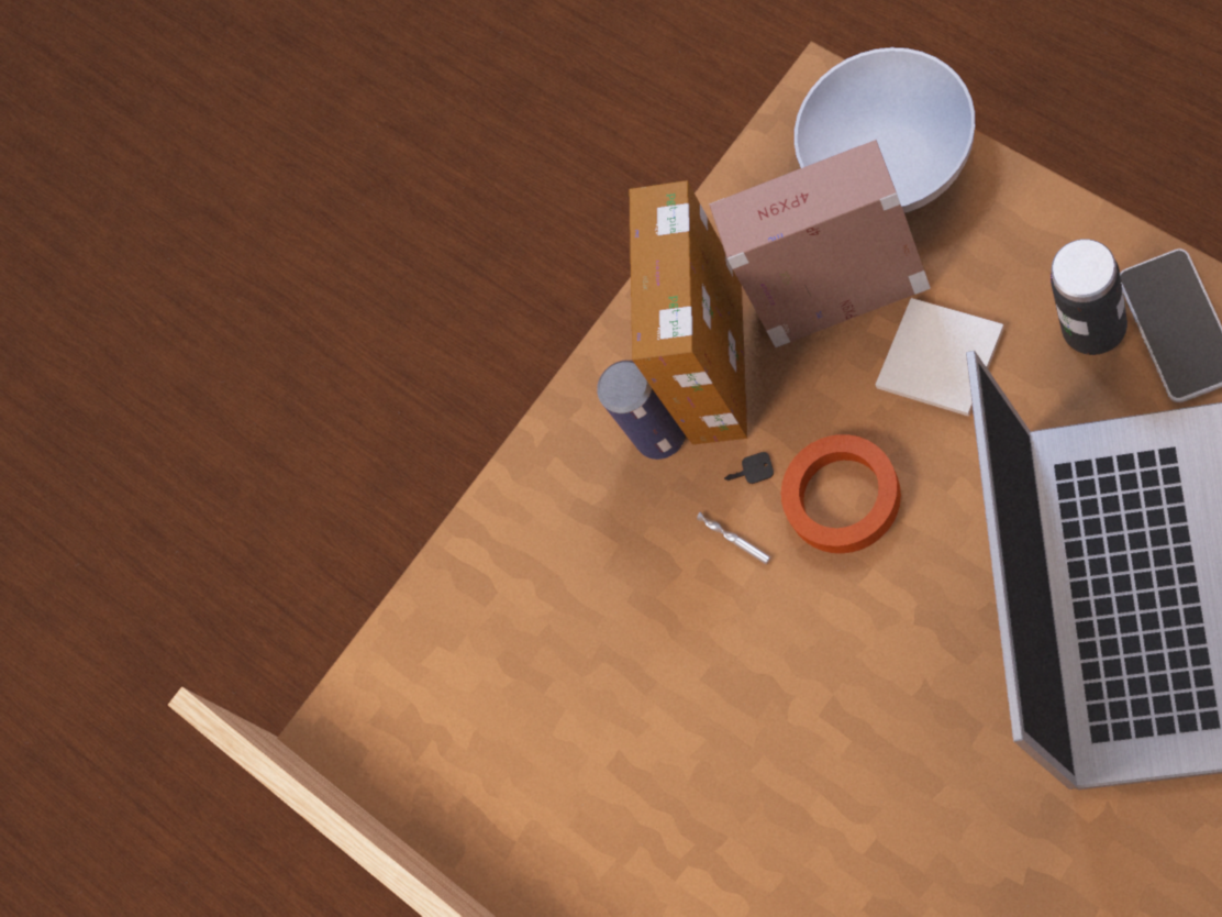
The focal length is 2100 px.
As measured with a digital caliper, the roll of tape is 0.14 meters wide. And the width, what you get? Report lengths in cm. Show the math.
Physical span ≈ 14.0 cm (given)
Answer: 14.0 cm
